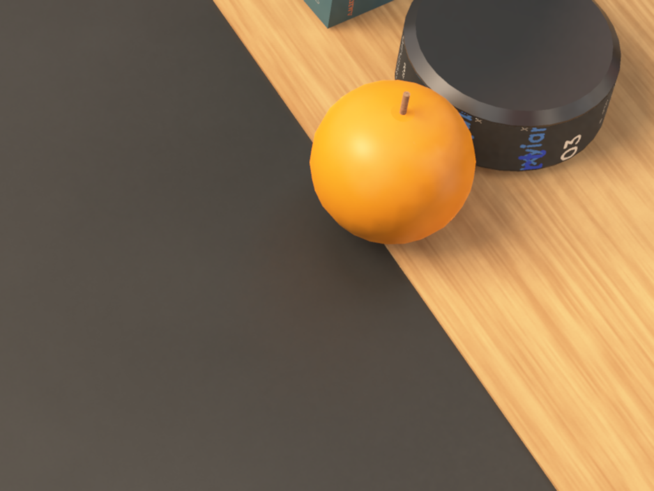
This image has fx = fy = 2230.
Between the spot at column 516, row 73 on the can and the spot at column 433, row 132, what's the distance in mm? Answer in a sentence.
The straight-line distance between the spot at column 516, row 73 on the can and the spot at column 433, row 132 is 63 mm.
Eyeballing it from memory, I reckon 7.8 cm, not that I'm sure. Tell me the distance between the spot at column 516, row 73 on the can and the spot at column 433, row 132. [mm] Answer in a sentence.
Between the spot at column 516, row 73 on the can and the spot at column 433, row 132, the distance is 63 mm.
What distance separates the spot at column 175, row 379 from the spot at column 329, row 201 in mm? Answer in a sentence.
The 3D distance between the spot at column 175, row 379 and the spot at column 329, row 201 comes to 86 mm.
